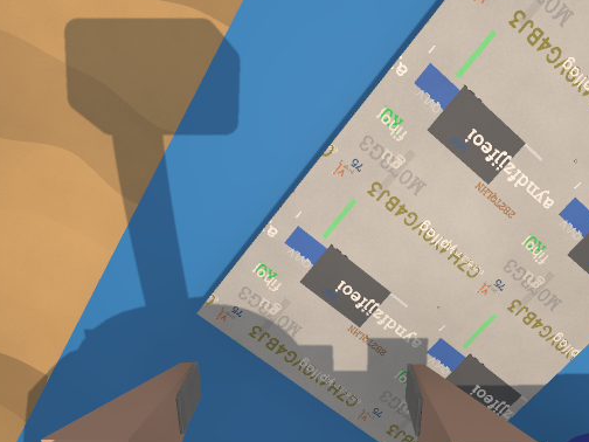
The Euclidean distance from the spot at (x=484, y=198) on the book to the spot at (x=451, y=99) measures 4 cm.
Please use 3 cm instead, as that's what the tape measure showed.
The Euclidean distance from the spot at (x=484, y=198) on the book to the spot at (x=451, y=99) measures 3 cm.
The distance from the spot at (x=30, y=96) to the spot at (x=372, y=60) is 10 cm.
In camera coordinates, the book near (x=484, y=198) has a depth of 12 cm.
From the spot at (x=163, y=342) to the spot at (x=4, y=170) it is 7 cm.
